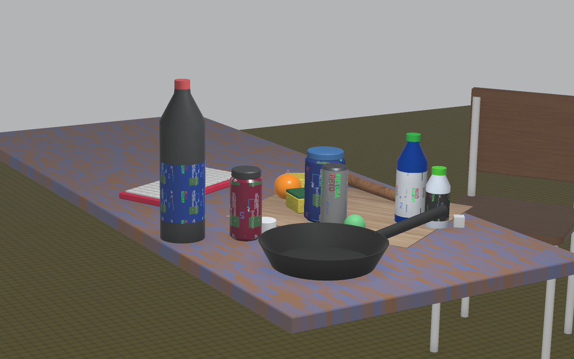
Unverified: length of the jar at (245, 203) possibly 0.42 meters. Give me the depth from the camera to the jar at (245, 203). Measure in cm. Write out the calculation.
Physical size: about 14.6 cm
Edges: (245, 165), (245, 241)
Apparent size = 241 - 165 = 76 px
Focal length: about 1240 px
Depth = focal length * physical size / apparent size = 1240 * 14.6 / 76 = 238.2 cm
